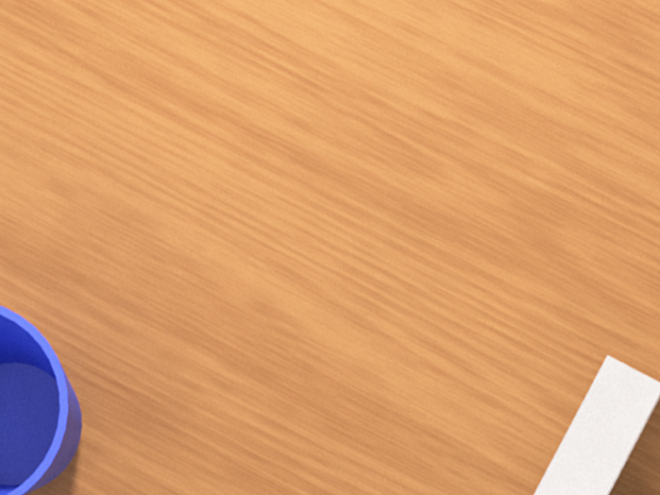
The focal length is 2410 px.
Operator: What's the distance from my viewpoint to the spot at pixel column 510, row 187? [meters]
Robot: 0.987 m or so.
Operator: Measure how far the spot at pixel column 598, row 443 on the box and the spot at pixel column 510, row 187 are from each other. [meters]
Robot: I'd say 0.118 m.
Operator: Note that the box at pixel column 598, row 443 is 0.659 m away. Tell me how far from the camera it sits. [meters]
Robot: Depth: 0.659 m.
